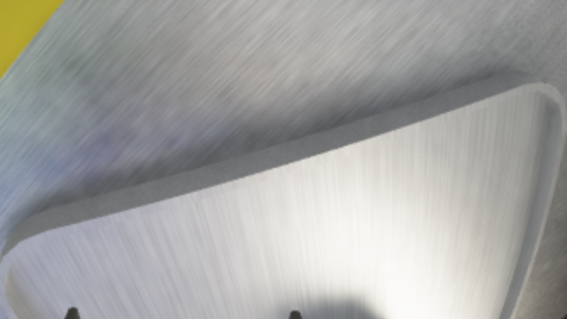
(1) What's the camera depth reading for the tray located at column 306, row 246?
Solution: 18.7 cm
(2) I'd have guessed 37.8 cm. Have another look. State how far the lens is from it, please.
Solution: 18.7 cm
